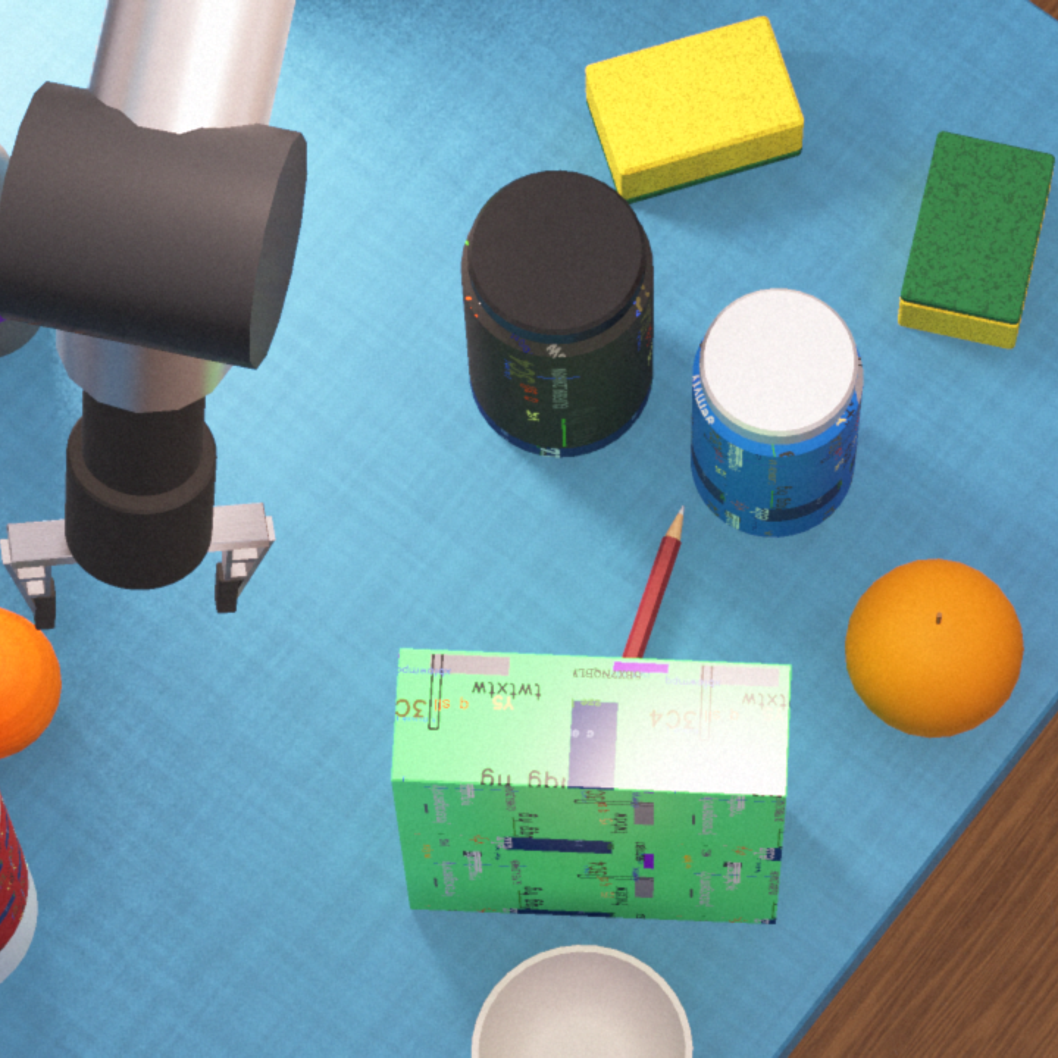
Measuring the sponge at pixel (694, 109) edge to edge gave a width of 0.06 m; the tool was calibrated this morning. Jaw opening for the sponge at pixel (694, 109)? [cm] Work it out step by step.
Real size = 6.0 cm, as given
Answer: 6.0 cm
